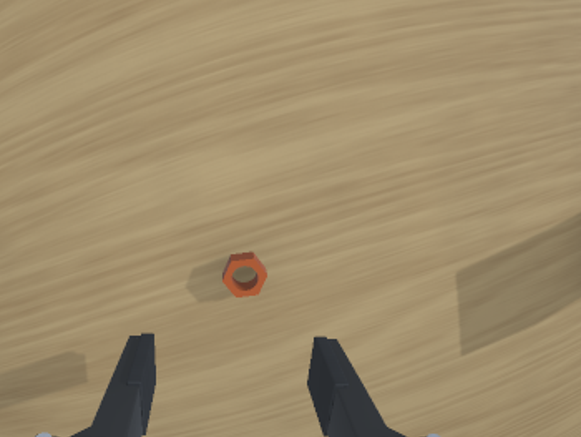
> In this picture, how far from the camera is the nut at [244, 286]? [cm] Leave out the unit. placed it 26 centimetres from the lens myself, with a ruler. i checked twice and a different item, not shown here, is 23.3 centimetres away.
26
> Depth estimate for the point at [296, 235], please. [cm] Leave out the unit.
26.3
